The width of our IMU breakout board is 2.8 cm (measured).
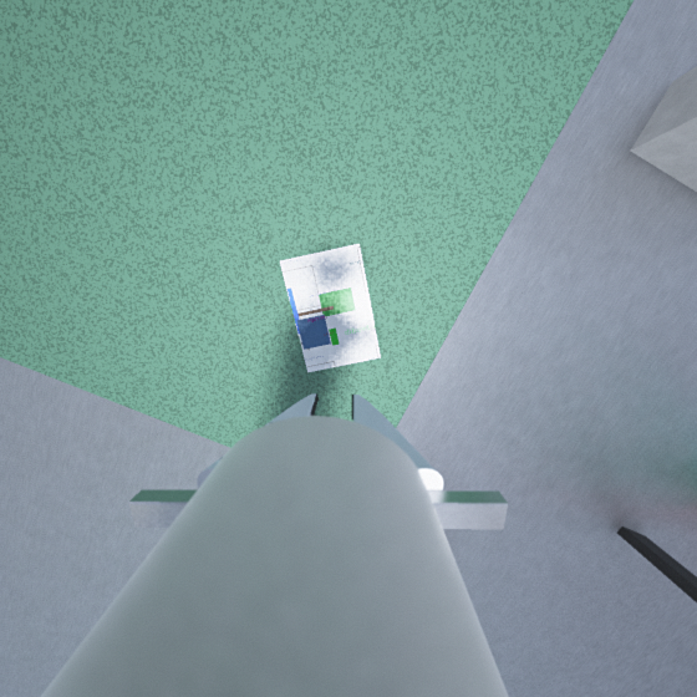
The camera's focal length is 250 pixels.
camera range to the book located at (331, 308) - 44.2 cm.
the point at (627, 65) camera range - 92 cm.
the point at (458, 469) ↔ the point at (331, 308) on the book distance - 124.1 cm.
